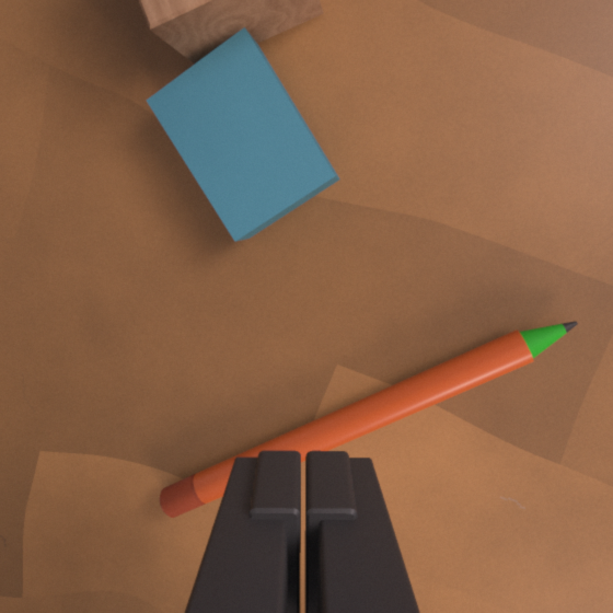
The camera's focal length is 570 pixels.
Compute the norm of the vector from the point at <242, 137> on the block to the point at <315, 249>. 3.6 cm
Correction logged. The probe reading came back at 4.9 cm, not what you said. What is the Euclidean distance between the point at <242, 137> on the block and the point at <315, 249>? 4.9 cm
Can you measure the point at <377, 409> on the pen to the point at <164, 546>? 11.4 cm
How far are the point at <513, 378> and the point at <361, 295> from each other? 6.4 cm
